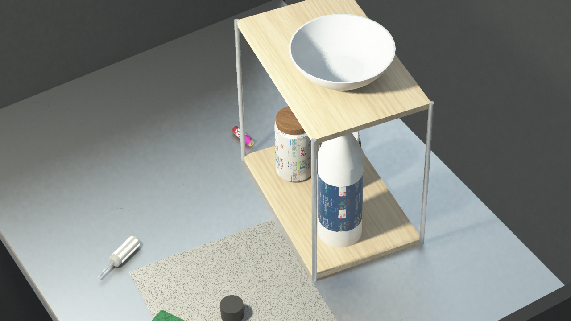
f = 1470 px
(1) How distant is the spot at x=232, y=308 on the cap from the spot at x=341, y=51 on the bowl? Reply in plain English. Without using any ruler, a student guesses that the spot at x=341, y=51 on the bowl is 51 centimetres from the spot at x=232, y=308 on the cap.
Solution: The distance is about 46 centimetres.
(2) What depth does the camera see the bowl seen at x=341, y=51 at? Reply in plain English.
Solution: I'd estimate 238 centimetres.
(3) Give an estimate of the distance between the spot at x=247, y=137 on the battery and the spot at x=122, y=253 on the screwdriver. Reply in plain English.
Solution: About 35 centimetres.
